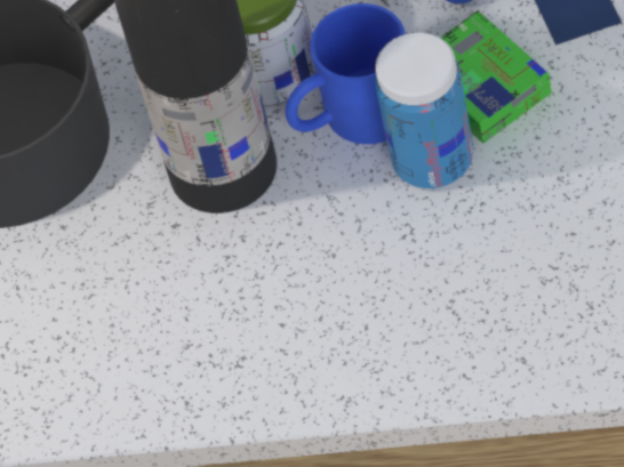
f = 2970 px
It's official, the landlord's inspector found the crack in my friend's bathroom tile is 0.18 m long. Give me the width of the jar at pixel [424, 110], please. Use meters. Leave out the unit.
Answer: 0.06
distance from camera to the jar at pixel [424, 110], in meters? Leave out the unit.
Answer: 2.26
